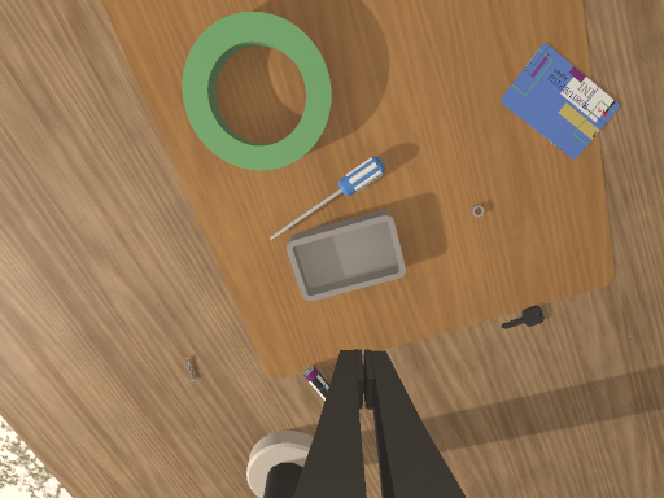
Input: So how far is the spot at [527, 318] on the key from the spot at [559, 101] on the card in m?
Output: Straight line: 0.199 m.
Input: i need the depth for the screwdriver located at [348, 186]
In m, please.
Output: I'd say 0.348 m.
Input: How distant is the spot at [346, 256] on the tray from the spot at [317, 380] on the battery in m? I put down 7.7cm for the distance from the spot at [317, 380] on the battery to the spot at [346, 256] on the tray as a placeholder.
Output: Around 0.132 m, point to point.
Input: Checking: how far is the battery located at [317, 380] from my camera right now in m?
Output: 0.413 m or so.
